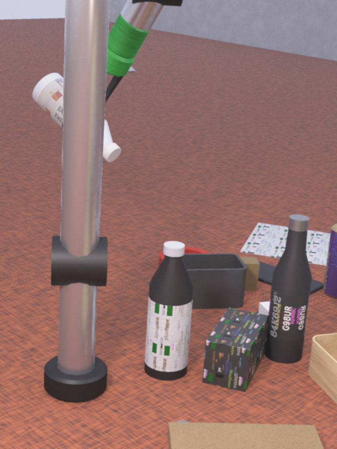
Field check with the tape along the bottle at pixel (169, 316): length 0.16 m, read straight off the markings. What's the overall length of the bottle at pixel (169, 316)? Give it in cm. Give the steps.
Actual size = 16.0 cm (from the question)
There's nothing to calculate: the length is 16.0 cm.
